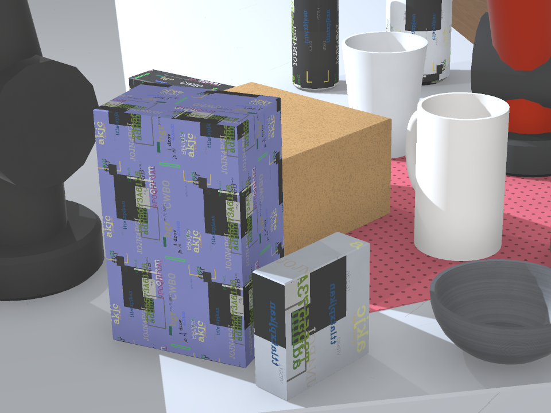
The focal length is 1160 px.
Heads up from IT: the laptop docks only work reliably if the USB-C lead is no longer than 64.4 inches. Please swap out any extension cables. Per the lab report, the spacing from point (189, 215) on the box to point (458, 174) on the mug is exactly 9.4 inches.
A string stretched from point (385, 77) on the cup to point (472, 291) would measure 12.6 inches.
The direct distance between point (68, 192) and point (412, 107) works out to 13 inches.
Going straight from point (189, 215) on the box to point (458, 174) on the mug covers 9.4 inches.
